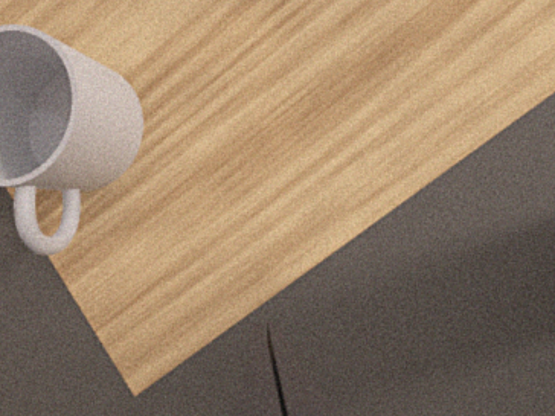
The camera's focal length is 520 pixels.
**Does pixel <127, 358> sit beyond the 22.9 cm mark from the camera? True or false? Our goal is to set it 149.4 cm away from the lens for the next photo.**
true

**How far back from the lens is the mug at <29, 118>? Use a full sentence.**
The mug at <29, 118> sits 32.1 cm from the camera.

